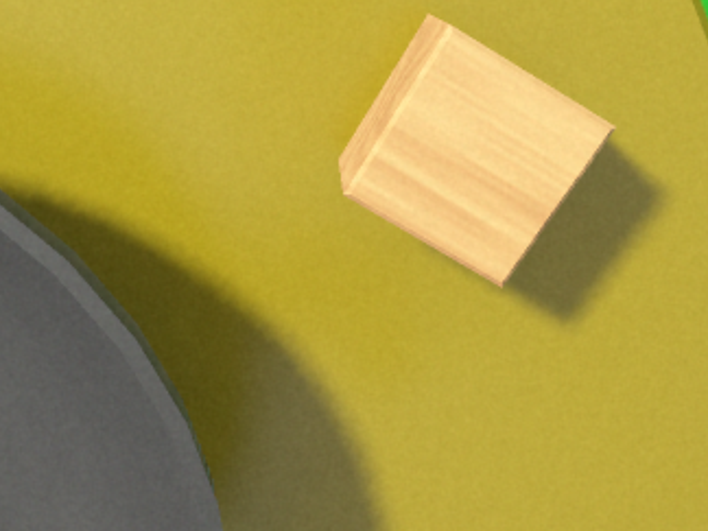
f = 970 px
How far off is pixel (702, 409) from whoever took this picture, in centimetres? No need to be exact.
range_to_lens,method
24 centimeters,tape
24 centimeters

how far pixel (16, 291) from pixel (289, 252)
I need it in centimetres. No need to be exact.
6 centimeters

